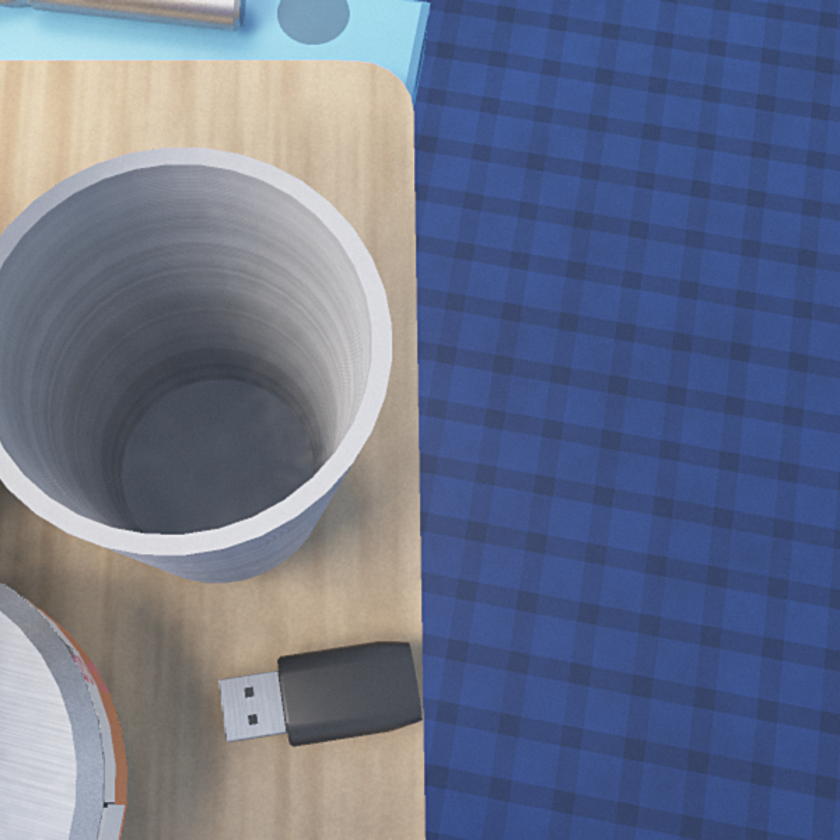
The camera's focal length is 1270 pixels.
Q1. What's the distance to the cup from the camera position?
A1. roughly 25.9 cm

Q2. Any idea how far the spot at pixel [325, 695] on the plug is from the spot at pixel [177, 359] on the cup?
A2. roughly 7.4 cm

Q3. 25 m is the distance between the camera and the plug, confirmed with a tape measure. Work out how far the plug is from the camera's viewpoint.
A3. About 24.6 cm, going by the photo. Is 25 m a typo?

